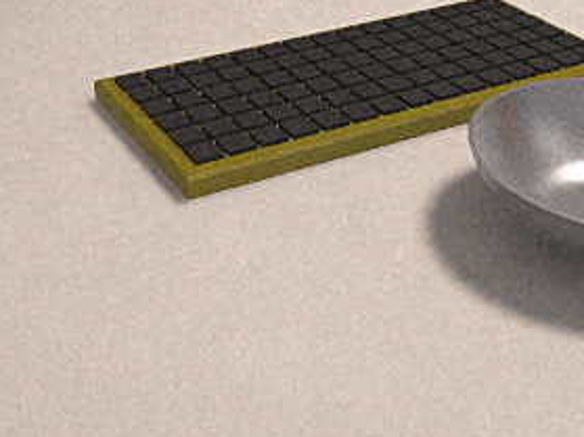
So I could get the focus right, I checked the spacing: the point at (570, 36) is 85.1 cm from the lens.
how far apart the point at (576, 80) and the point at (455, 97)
9.8 cm.
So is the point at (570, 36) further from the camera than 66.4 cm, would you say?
Yes.
